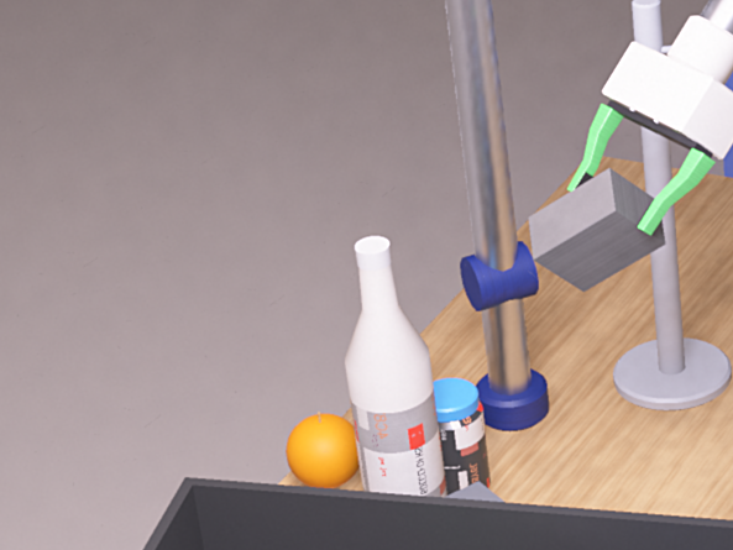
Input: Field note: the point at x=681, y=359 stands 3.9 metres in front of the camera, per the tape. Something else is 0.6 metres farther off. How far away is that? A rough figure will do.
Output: 4.5 metres.
